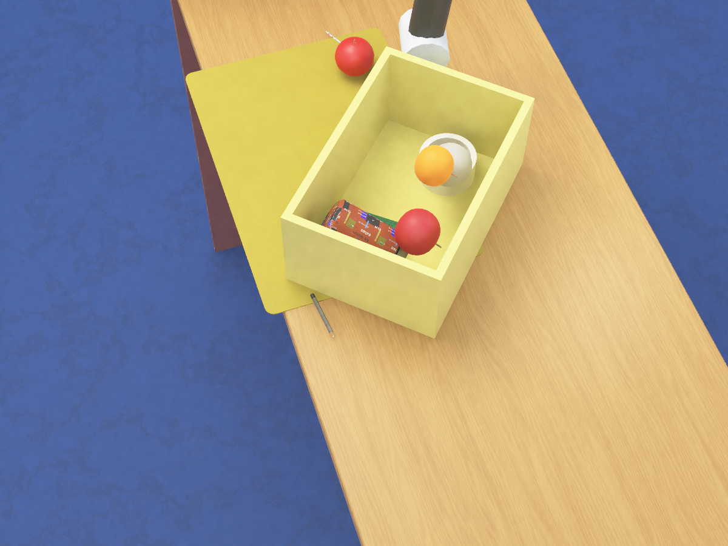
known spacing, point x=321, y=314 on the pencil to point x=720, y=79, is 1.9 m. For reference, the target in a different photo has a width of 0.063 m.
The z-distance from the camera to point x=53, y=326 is 2.93 m.
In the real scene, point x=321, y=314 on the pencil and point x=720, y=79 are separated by 1.9 m, point to point.
